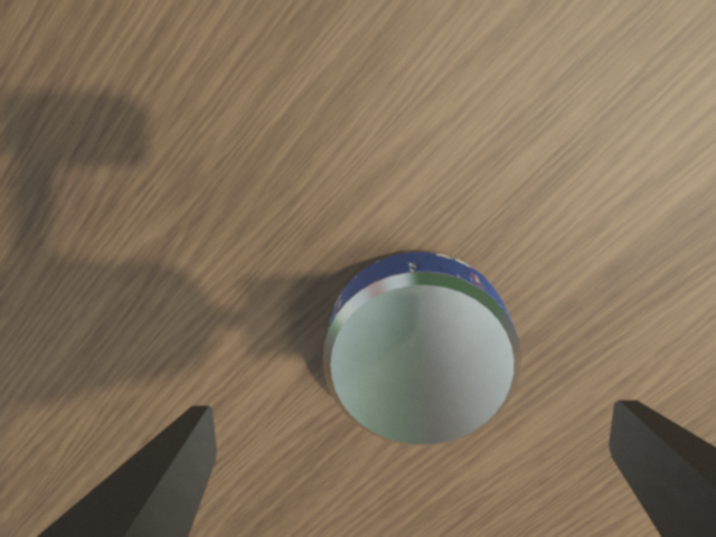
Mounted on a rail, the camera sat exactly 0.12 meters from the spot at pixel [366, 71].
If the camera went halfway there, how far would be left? That would be 0.06 meters.
